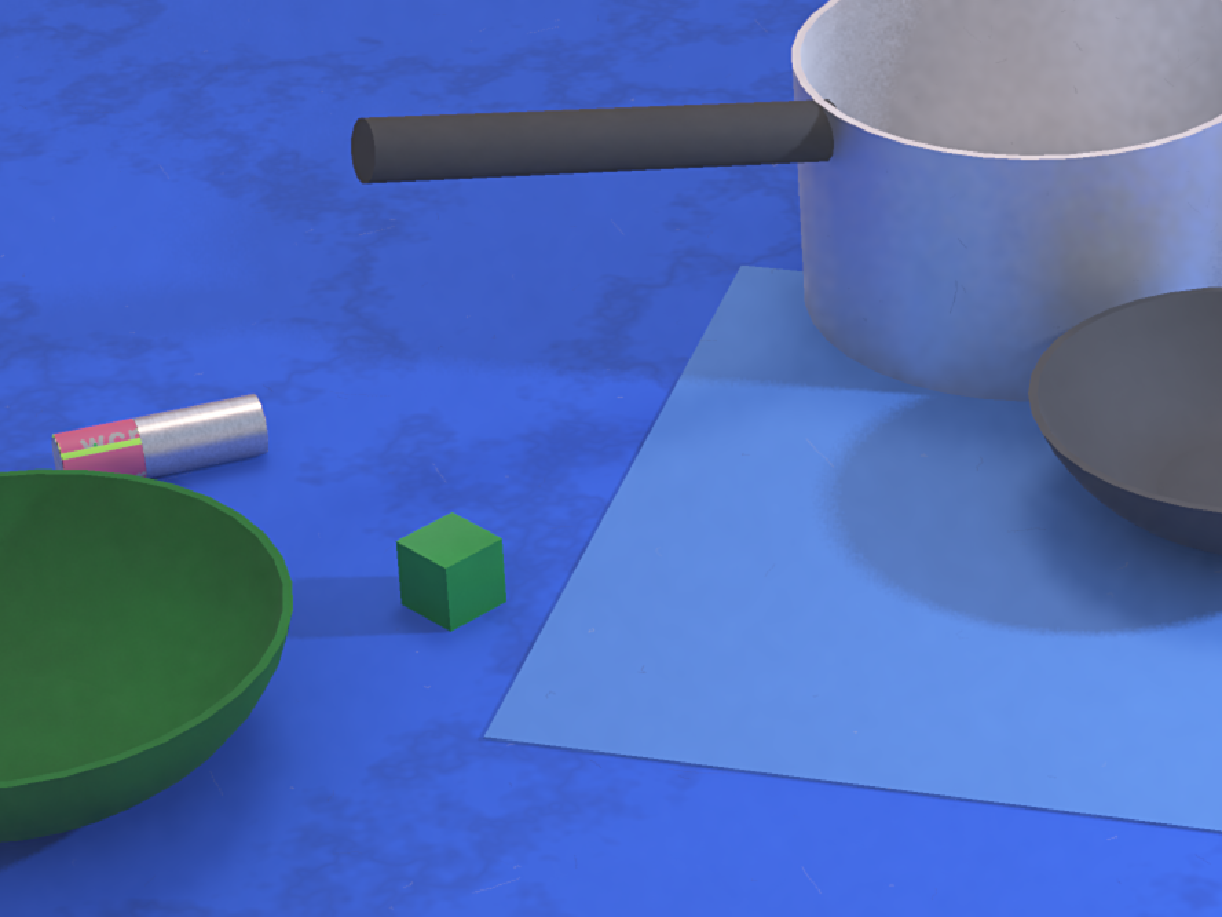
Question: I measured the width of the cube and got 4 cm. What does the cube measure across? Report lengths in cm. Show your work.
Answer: True span ≈ 4.0 cm, as given
No estimate is needed, so the answer is 4.0 cm.
